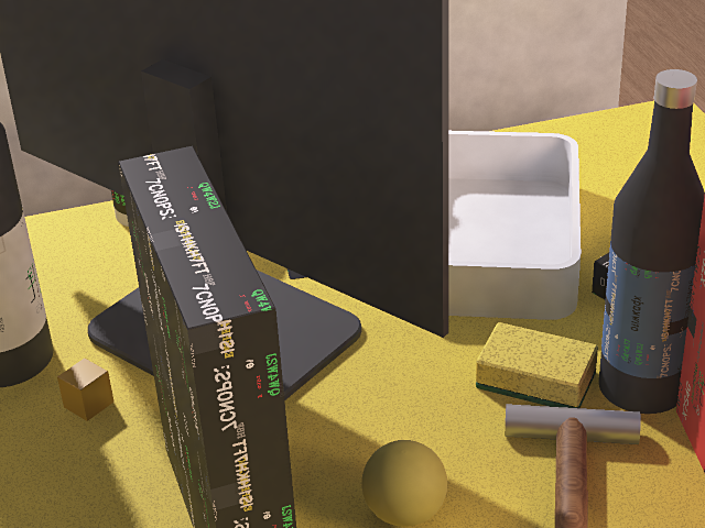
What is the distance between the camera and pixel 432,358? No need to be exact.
123 cm
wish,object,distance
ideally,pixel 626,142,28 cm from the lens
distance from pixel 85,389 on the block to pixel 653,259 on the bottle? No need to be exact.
49 cm
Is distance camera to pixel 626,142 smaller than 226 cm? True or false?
true
